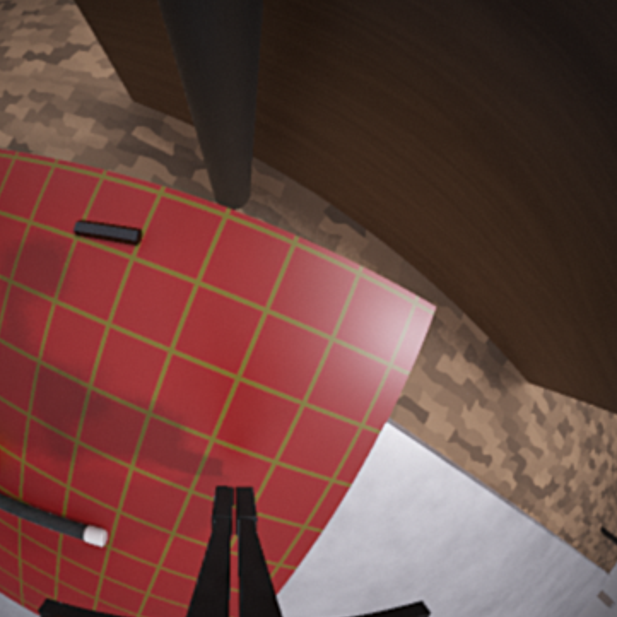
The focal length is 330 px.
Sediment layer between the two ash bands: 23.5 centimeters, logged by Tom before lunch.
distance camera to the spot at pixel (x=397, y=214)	66 centimeters
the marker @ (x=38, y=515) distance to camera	11.8 centimeters
